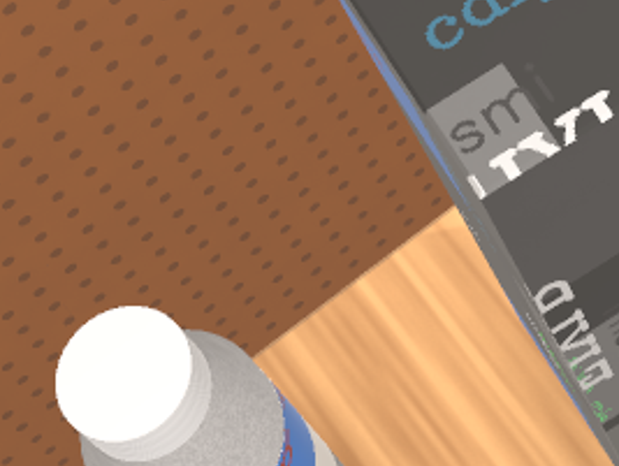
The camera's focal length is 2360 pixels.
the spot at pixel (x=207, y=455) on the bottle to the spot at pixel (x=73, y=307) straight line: 0.588 m.
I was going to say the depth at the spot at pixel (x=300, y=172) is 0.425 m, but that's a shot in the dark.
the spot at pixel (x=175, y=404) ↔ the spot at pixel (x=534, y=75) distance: 0.138 m.
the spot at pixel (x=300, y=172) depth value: 1.106 m.
